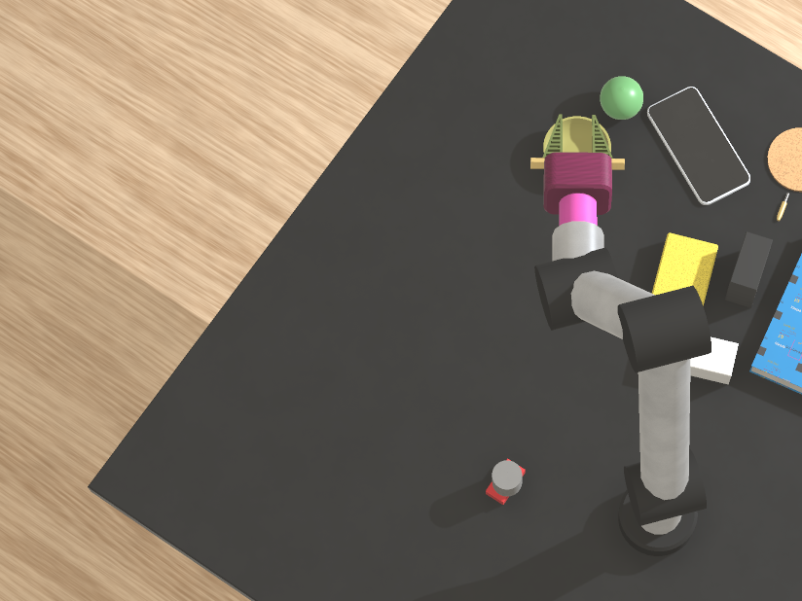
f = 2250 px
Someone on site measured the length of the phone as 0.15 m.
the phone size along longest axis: 0.15 m
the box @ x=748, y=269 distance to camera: 2.71 m
